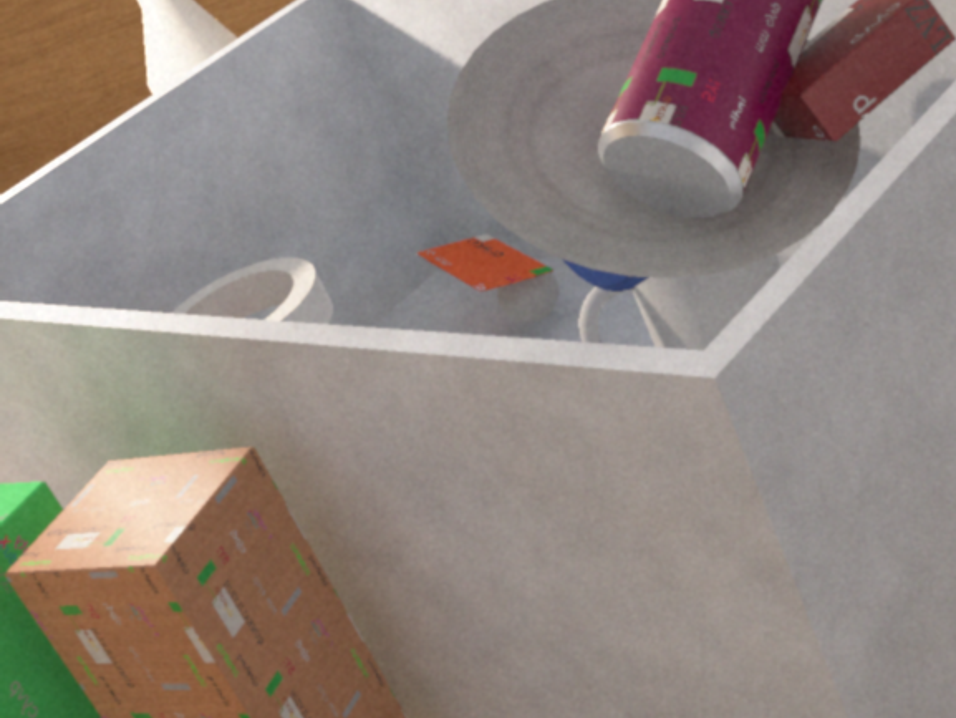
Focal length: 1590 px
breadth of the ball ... 3.7 centimetres
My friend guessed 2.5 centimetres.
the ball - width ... 3.7 centimetres
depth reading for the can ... 66.3 centimetres
